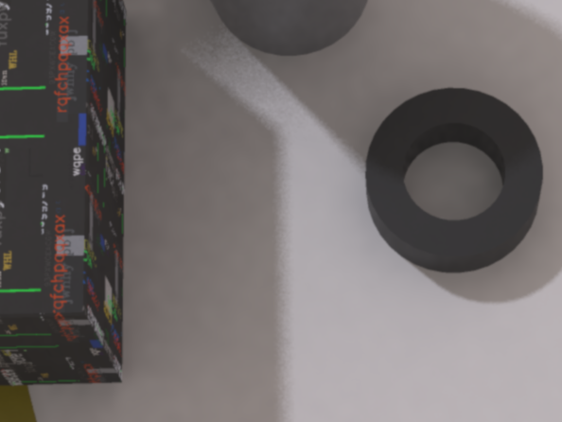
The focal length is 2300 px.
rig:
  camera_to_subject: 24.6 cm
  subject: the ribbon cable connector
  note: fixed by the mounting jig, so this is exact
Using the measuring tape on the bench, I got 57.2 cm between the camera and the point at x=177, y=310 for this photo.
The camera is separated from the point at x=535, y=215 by 57.1 cm.
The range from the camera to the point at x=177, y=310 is 57.2 cm.
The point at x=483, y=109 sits 56.7 cm from the camera.
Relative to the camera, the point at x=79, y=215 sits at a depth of 51 cm.
